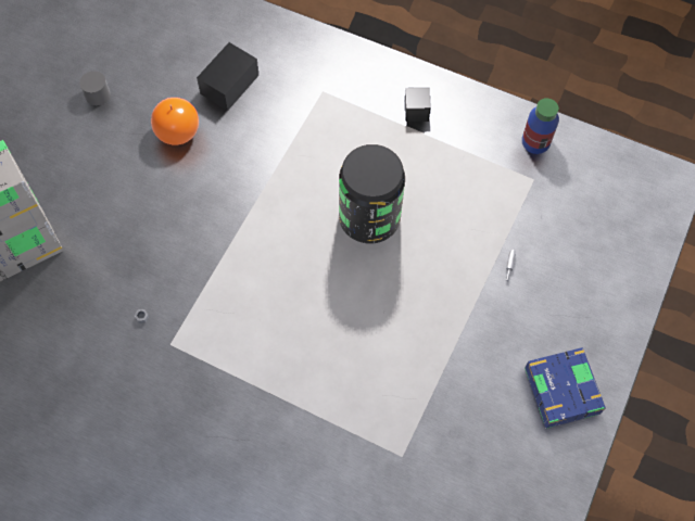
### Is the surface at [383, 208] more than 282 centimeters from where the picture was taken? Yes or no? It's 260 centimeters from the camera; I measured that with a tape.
No.

